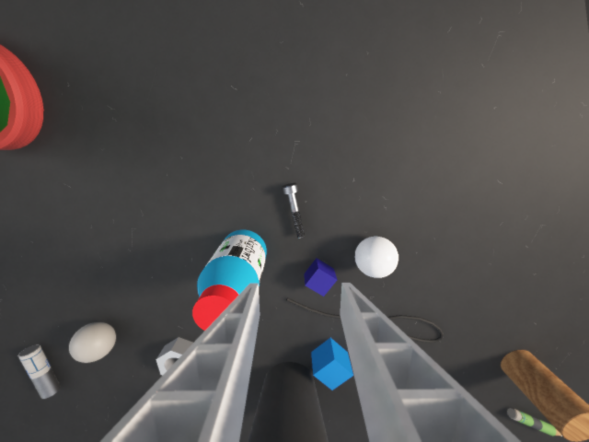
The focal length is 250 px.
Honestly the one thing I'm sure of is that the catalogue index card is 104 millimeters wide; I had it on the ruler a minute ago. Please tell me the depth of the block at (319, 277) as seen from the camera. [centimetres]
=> 24.6
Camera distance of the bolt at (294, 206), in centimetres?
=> 23.6
